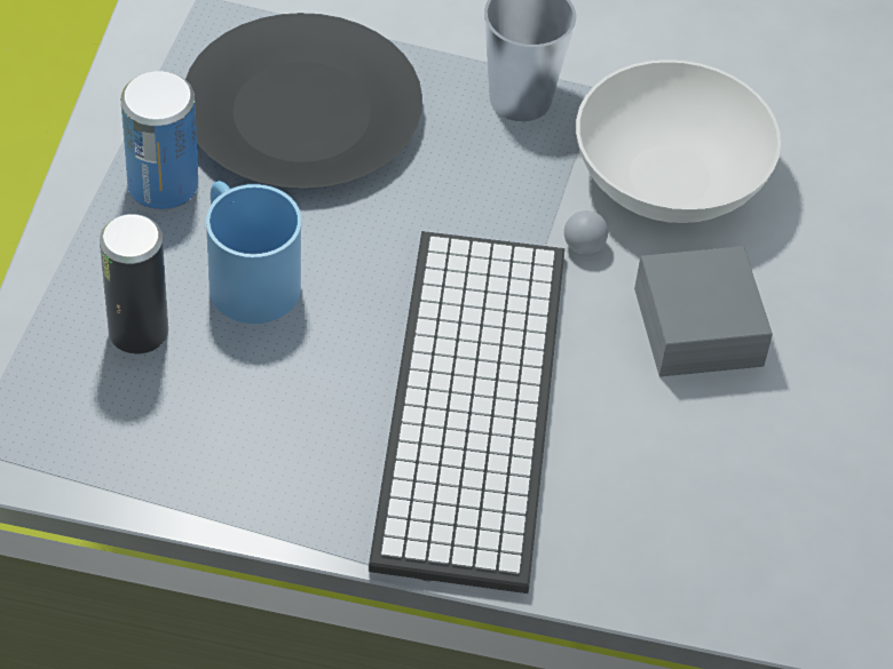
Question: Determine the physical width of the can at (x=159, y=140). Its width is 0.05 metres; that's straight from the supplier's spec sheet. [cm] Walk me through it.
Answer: Real span ≈ 5.0 cm (from the question)
There's nothing to calculate: the width is 5.0 cm.
